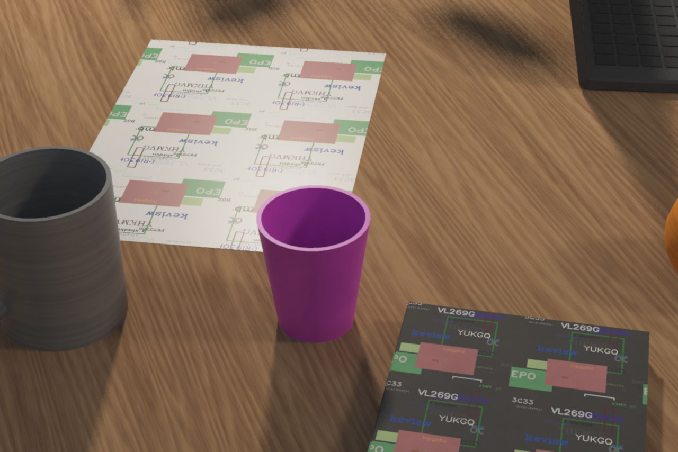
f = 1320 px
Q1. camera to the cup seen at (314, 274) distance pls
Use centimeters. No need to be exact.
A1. 80

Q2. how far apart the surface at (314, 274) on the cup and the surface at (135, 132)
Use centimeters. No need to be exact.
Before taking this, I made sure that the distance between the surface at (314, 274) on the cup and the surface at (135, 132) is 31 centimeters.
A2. 31

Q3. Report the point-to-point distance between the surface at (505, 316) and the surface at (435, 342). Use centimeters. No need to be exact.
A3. 5

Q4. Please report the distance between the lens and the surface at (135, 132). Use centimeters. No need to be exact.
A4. 106

